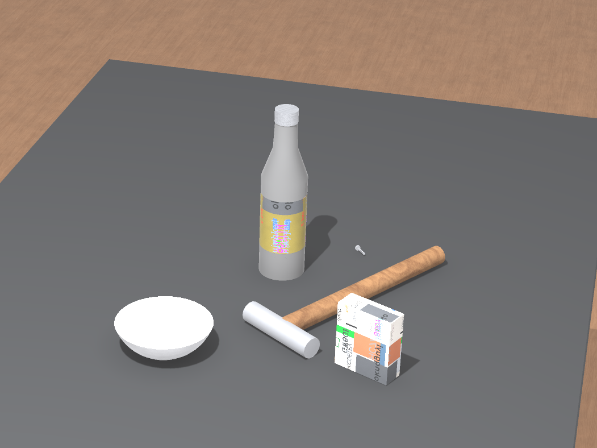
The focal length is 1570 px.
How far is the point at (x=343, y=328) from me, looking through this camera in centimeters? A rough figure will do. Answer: About 184 centimetres
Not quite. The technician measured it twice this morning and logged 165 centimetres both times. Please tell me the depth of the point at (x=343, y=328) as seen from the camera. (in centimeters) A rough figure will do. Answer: 165 centimetres
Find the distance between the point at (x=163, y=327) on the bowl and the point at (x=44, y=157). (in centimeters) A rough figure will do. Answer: About 46 centimetres
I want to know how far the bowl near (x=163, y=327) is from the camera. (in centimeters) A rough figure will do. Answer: About 172 centimetres
